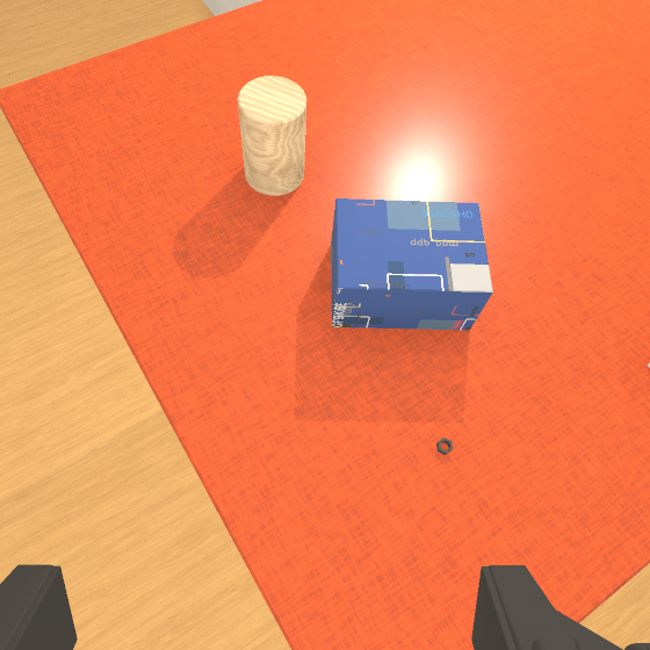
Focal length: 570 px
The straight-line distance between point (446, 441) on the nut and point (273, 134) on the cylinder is 25.5 cm.
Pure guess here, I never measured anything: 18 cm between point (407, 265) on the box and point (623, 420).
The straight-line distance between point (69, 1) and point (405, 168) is 192.6 cm.
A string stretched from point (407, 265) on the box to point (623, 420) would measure 19.4 cm.
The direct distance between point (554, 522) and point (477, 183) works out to 28.7 cm.
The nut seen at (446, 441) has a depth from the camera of 39.6 cm.
